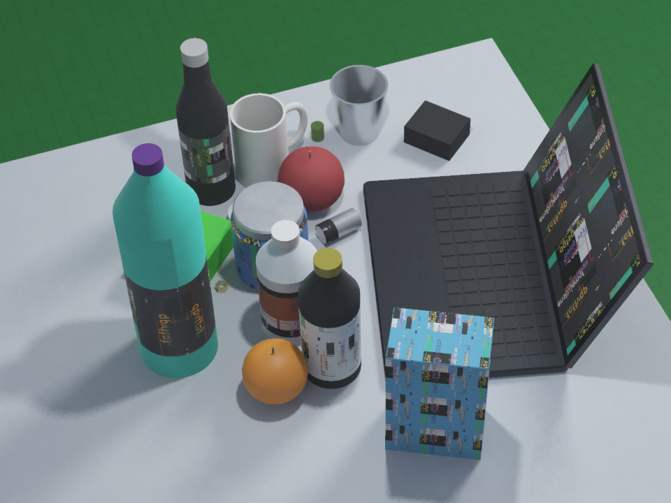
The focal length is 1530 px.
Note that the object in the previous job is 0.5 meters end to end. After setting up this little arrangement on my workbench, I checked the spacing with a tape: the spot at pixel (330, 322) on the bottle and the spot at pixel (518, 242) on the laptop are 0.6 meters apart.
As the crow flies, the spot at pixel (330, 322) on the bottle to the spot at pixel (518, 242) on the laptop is 0.6 meters.
